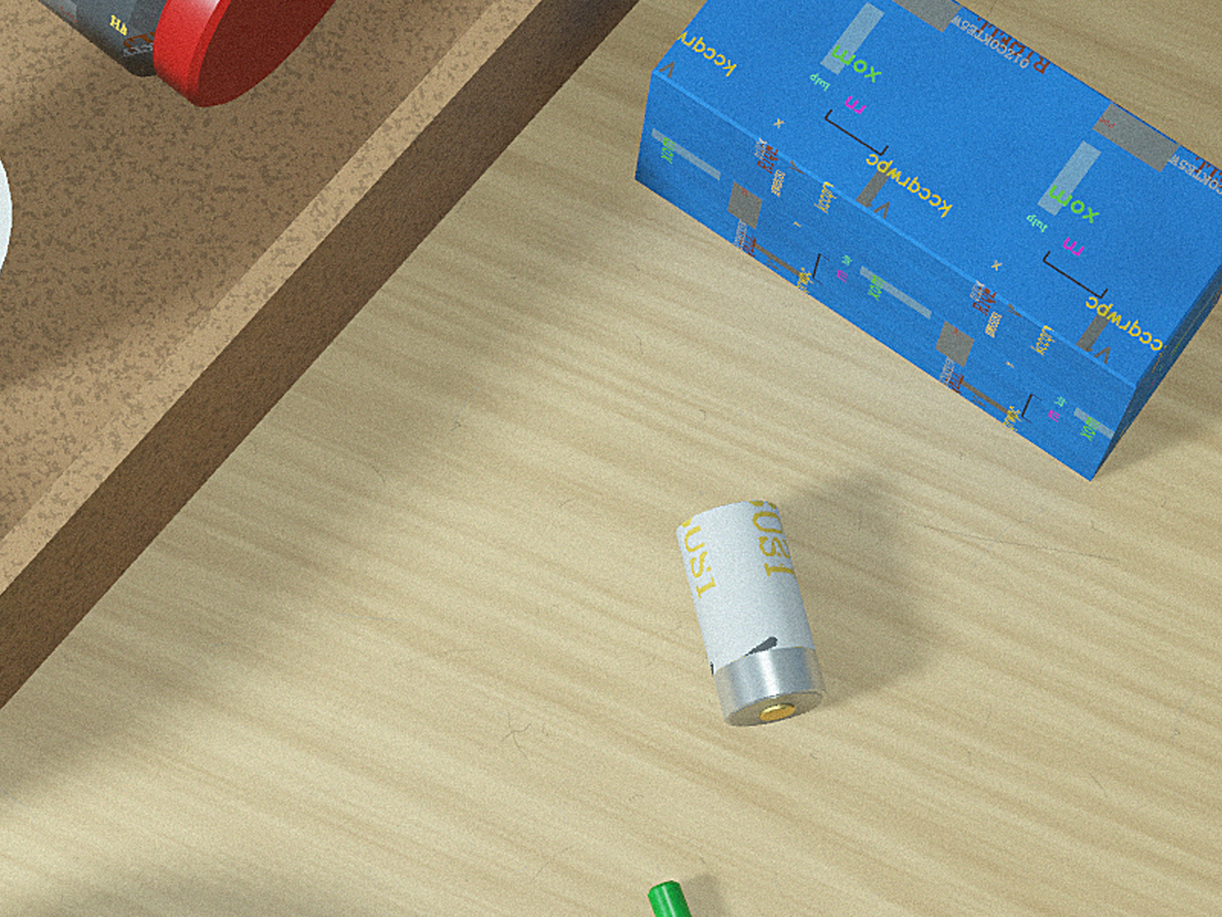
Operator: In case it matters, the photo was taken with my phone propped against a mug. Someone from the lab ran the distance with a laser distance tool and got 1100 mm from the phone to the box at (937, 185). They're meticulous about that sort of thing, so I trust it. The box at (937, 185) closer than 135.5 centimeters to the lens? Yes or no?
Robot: yes
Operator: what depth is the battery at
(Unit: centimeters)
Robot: 110.4 centimeters
